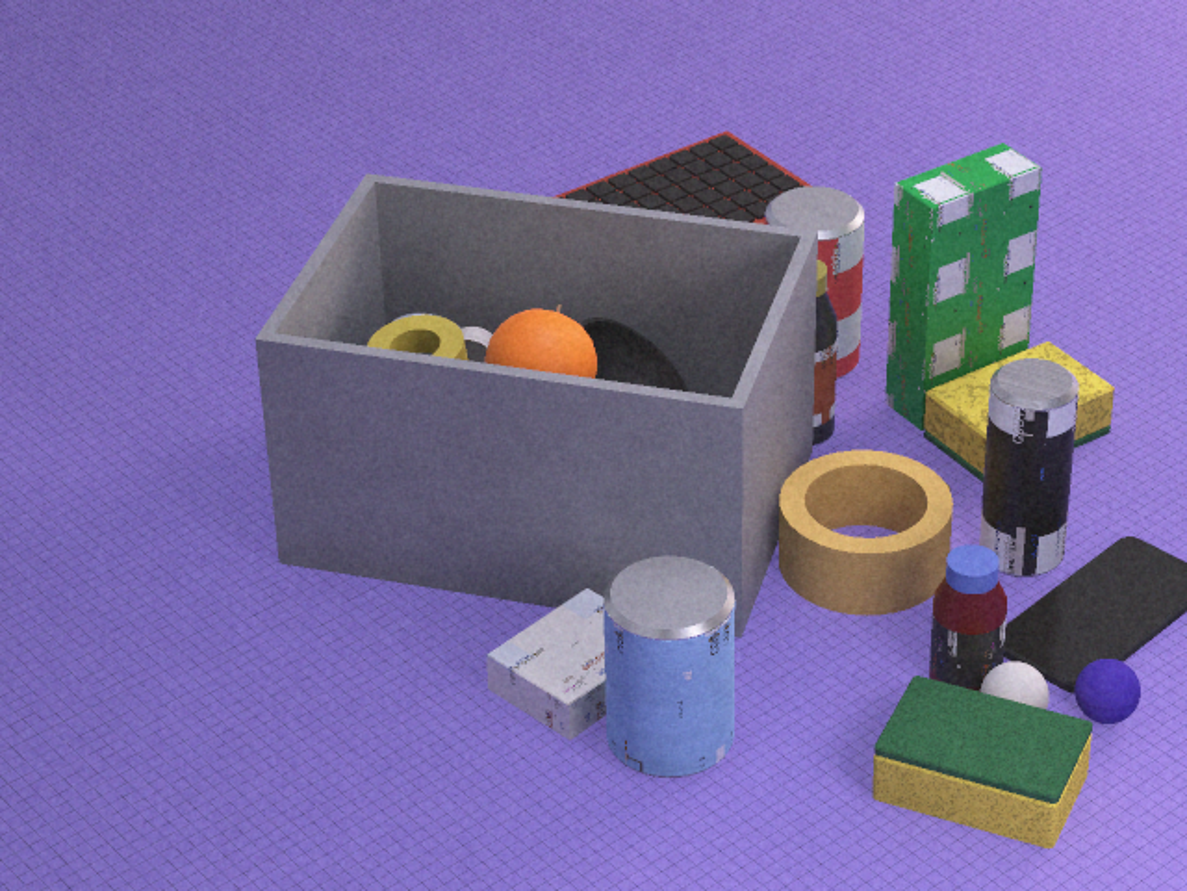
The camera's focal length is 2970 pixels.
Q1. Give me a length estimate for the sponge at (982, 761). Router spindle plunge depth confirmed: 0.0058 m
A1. 0.11 m

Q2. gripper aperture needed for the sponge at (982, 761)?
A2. 0.08 m

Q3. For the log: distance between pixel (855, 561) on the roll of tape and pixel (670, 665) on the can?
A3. 0.19 m

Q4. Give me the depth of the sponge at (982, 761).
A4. 1.65 m

